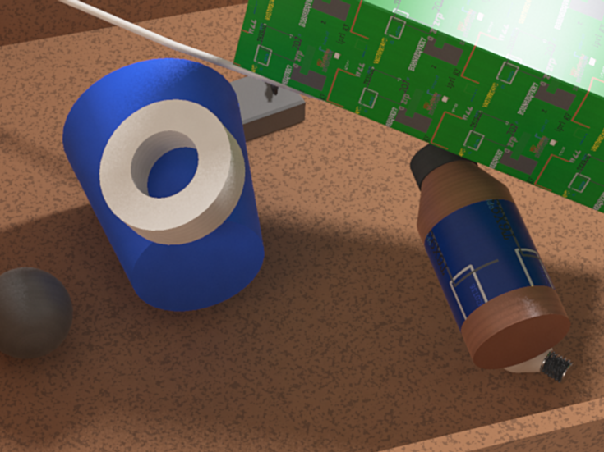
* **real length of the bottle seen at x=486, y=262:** 11 cm.
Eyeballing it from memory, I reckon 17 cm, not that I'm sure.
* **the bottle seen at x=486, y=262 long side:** 11 cm.
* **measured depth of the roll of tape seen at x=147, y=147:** 70.4 cm.
